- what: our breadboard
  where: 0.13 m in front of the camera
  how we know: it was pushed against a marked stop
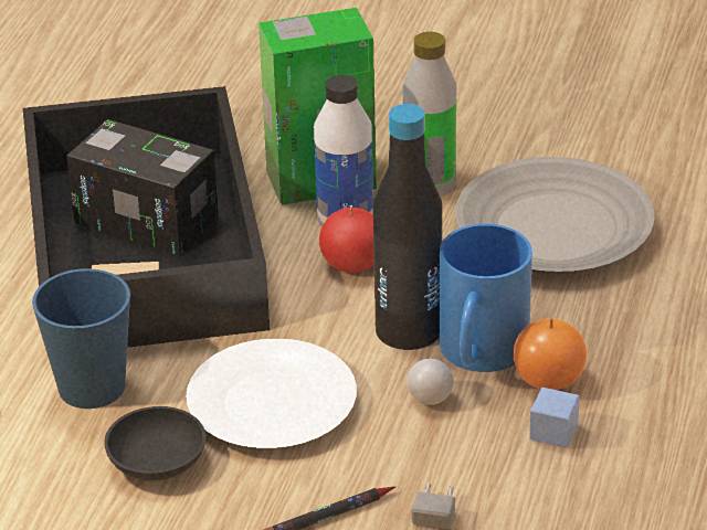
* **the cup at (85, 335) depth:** 1.88 m.
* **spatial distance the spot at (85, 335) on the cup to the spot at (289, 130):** 0.35 m.
